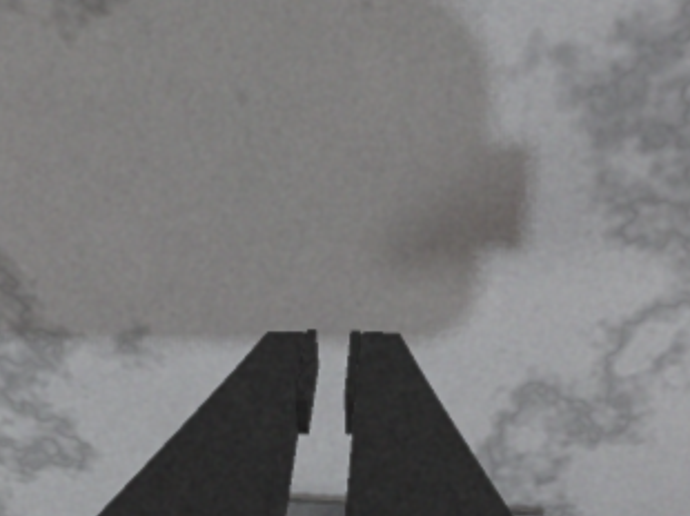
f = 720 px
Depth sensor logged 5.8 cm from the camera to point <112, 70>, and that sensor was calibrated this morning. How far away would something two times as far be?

That would be 11.6 cm.

